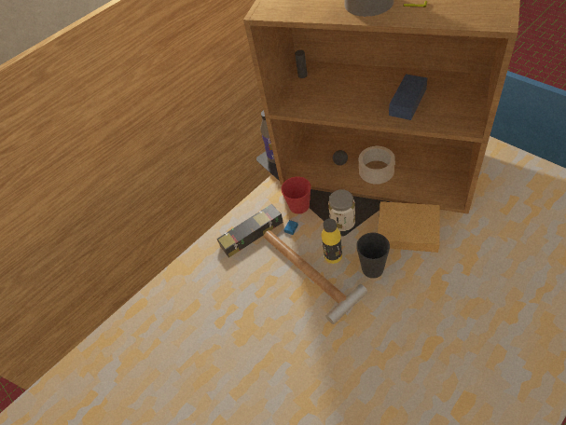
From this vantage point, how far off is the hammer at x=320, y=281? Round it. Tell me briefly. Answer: Depth: 44in.
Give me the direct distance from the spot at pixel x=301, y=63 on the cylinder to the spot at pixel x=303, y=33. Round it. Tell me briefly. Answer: Around 3in.
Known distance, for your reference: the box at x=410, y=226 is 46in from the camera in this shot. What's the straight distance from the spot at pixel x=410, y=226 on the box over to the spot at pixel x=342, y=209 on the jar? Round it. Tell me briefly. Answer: 7in
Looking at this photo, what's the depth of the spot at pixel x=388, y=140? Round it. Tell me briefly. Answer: The camera is 55in from the spot at pixel x=388, y=140.
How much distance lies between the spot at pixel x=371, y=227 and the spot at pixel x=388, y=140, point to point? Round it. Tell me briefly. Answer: It comes to 12in.
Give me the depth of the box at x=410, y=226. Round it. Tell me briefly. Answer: 46in, going by the figure you gave.
